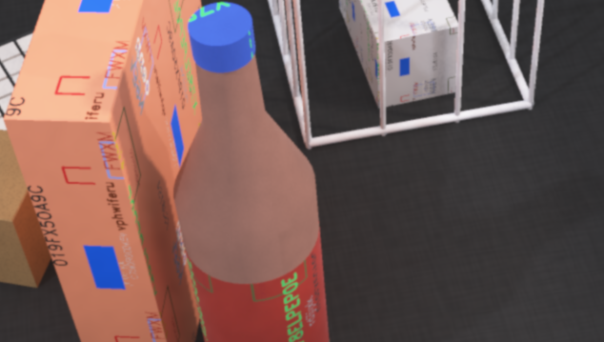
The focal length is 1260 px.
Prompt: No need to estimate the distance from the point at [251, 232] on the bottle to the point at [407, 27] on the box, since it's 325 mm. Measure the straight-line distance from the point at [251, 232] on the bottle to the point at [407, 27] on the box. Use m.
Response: 0.325 m

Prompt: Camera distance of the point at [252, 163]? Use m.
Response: 0.628 m

